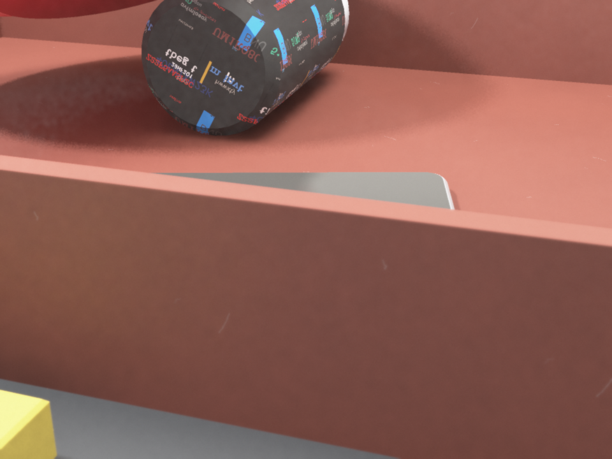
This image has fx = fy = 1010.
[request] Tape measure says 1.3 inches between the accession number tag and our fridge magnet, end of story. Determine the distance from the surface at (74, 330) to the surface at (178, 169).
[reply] about 7.5 inches
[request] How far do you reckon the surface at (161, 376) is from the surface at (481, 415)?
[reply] about 3.8 inches
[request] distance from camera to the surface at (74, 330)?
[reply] about 12.3 inches
